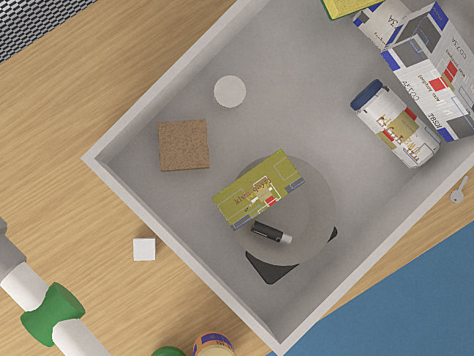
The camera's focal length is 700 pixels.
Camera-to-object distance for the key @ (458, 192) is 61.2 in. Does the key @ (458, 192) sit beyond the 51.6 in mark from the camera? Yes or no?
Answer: yes
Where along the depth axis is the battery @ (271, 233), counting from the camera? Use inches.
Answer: 58.5 in
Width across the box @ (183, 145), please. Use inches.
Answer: 4.1 in
